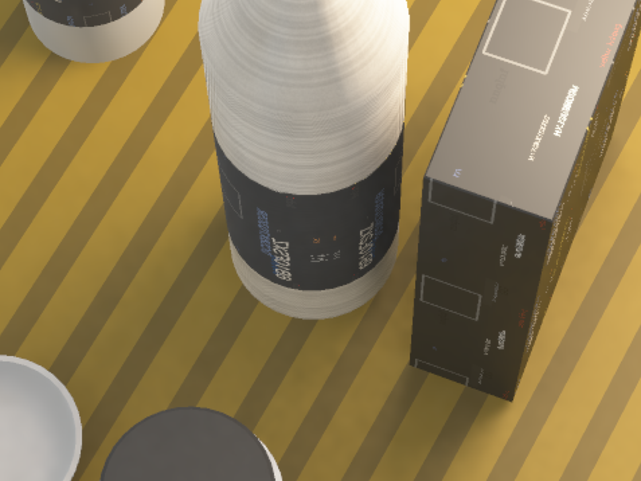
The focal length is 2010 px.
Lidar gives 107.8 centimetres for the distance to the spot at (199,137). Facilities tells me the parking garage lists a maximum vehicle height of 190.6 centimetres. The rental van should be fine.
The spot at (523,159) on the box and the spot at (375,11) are 8.5 centimetres apart.
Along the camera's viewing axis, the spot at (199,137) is 107.8 centimetres out.
